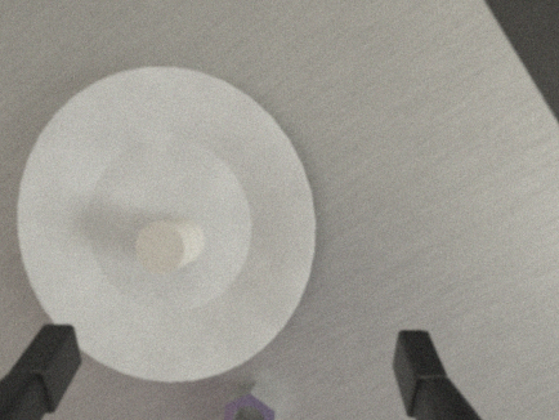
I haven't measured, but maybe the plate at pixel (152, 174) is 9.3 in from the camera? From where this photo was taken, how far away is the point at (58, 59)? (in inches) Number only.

14.2

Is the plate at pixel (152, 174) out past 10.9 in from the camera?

Yes.

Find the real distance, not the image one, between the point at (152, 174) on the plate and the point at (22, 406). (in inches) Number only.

10.4

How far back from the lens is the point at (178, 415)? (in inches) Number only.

14.3

